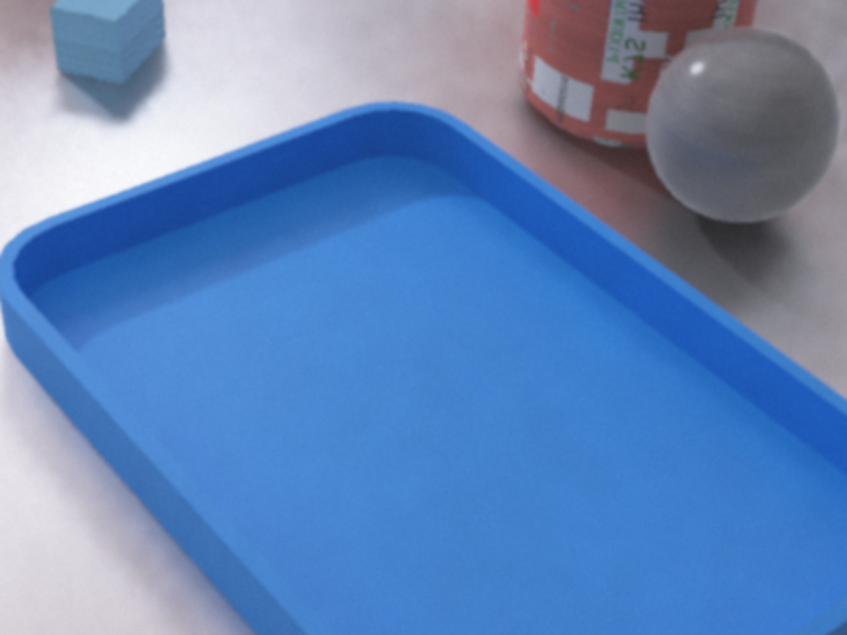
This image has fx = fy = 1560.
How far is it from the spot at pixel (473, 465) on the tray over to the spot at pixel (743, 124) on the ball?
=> Straight line: 0.15m.
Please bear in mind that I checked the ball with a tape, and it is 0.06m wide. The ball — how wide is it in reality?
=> 0.06m, as you mentioned.
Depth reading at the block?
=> Depth: 0.54m.
